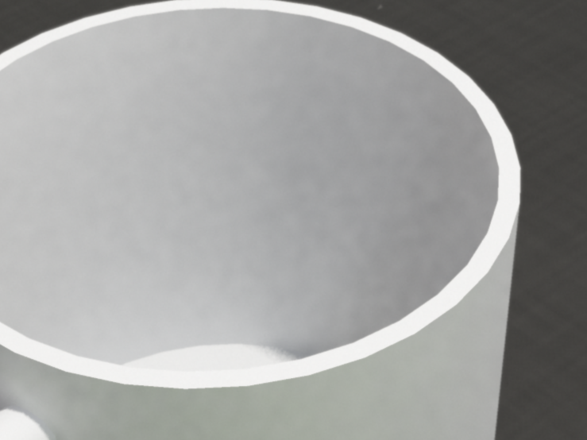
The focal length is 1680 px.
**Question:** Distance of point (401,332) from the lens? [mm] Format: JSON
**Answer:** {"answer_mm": 220}

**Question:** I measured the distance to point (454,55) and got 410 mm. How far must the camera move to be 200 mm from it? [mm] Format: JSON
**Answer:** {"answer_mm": 210}

